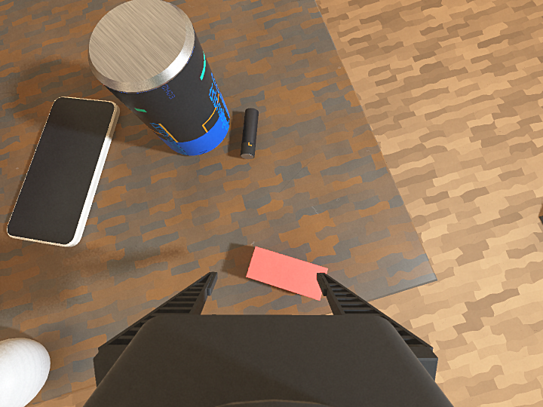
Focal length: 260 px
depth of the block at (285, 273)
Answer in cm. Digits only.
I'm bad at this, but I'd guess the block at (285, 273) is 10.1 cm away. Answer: 21.6
